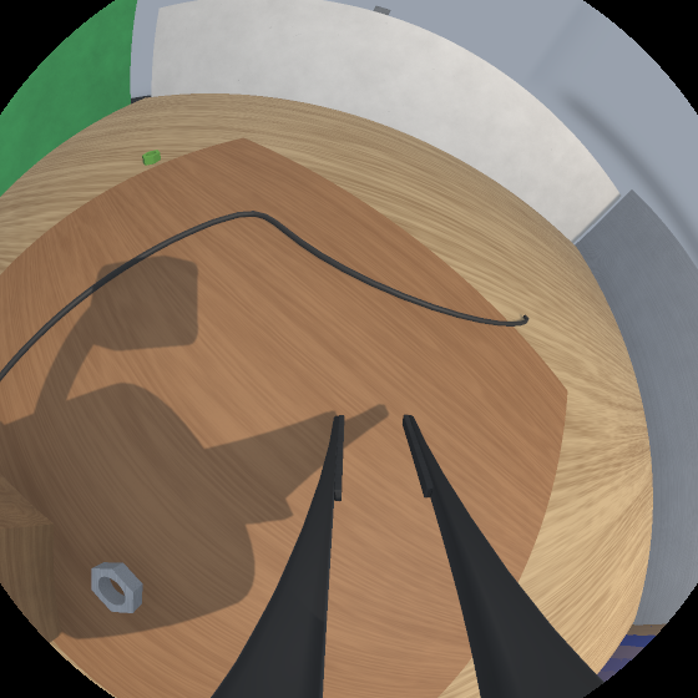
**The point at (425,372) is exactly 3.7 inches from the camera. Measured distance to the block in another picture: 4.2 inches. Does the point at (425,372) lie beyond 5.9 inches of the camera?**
No.

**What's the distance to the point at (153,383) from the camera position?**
2.4 inches.

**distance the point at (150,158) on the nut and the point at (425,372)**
7.9 inches.

